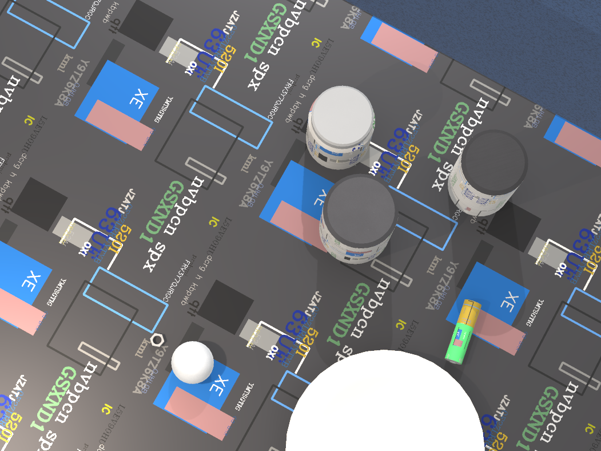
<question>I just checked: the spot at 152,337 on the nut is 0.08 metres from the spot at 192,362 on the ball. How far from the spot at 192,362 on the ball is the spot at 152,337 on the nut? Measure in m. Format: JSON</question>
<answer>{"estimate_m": 0.08}</answer>
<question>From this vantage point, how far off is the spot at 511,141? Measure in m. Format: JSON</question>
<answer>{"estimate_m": 2.05}</answer>
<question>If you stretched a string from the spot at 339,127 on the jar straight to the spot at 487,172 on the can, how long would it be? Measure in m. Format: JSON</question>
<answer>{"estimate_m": 0.2}</answer>
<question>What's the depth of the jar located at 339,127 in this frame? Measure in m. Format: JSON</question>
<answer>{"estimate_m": 2.07}</answer>
